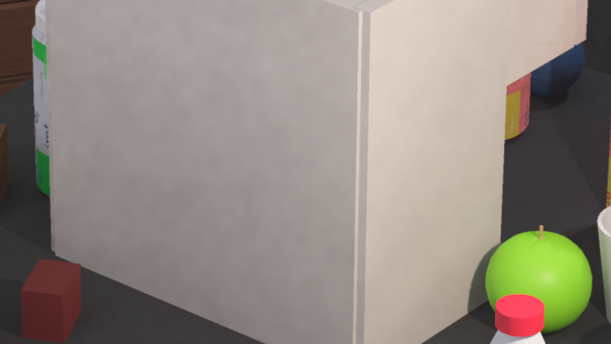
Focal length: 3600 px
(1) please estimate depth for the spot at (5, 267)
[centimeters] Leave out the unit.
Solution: 261
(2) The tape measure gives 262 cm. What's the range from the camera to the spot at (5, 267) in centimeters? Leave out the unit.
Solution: 262
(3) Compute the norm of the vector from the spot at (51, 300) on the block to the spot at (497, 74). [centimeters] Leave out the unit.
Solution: 35
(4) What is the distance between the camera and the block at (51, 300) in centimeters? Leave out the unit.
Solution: 251
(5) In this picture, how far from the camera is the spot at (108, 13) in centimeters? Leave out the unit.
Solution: 251
